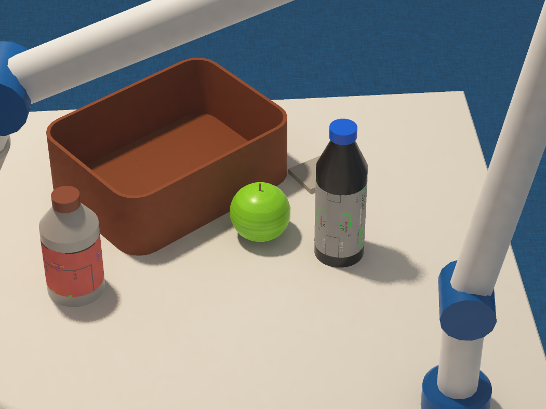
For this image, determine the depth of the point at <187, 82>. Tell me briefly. 1.86 meters.
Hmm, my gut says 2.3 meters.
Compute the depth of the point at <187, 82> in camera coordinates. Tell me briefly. 1.86 meters or so.
